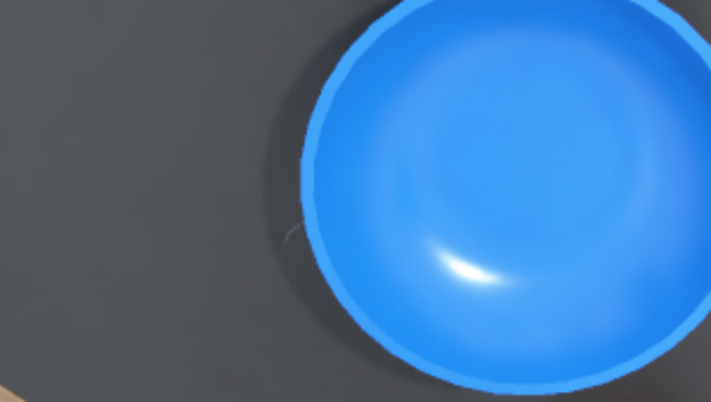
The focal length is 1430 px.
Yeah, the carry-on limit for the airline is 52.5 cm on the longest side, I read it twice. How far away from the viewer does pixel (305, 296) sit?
37.9 cm

